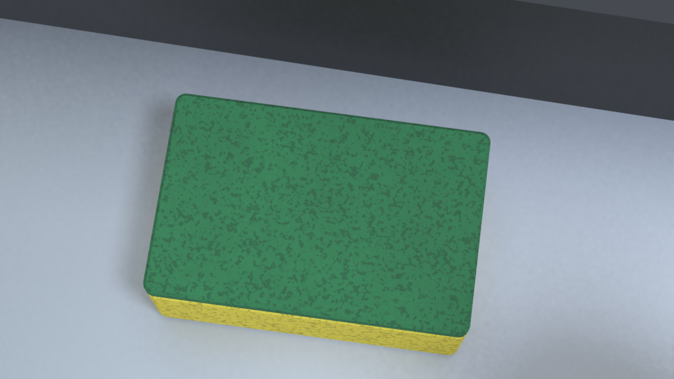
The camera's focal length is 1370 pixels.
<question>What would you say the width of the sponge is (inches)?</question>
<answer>3.7 inches</answer>
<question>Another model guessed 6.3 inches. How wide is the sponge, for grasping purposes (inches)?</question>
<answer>3.7 inches</answer>
